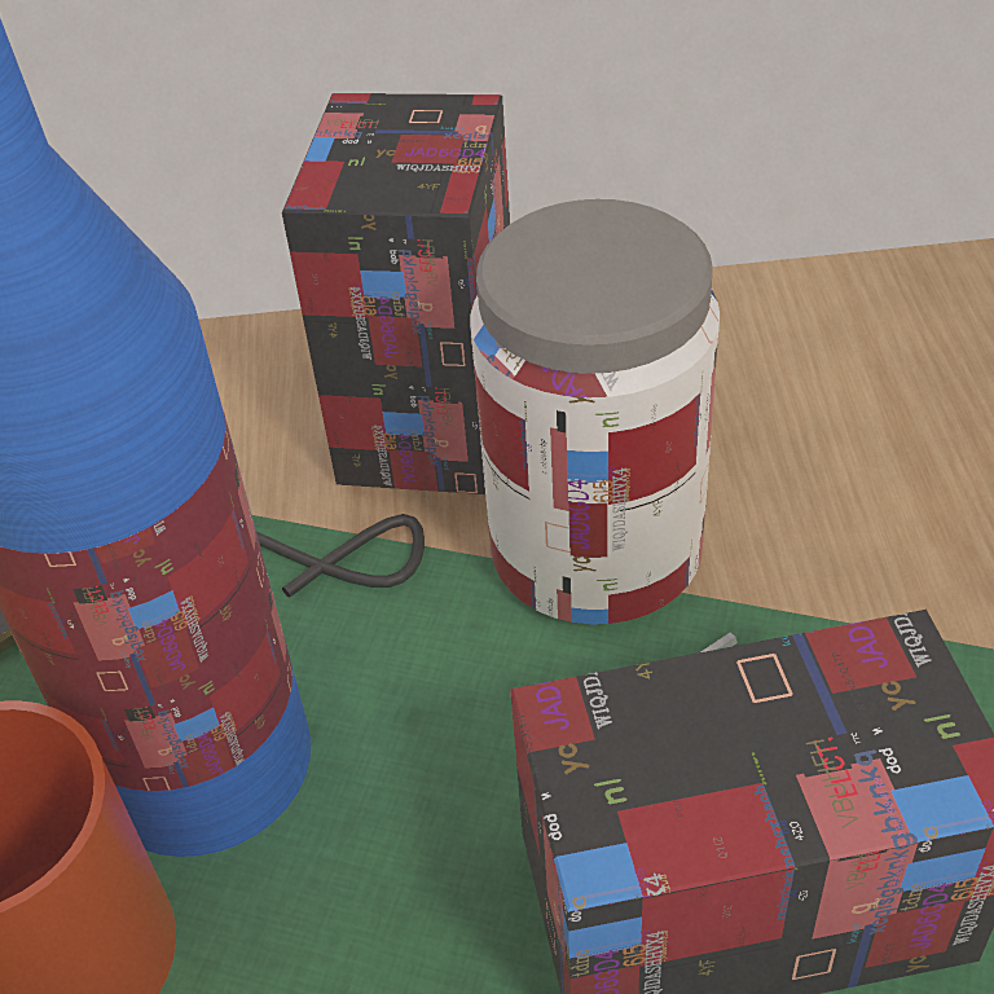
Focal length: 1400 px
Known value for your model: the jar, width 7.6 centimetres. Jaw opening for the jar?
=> 7.6 centimetres
